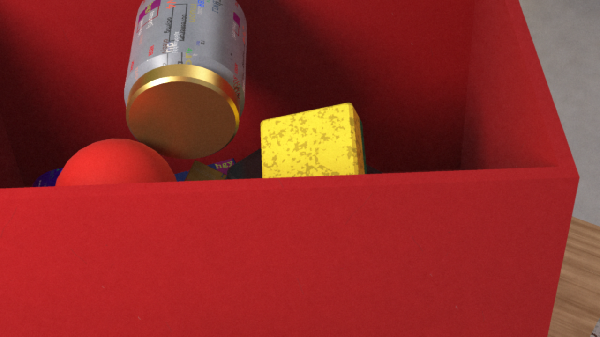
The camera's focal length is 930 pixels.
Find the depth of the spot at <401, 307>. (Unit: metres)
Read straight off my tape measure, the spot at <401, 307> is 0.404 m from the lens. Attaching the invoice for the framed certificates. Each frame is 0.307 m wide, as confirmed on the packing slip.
0.404 m.

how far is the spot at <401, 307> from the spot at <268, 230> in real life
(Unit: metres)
0.074 m

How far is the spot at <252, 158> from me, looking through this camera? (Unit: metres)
0.493 m.

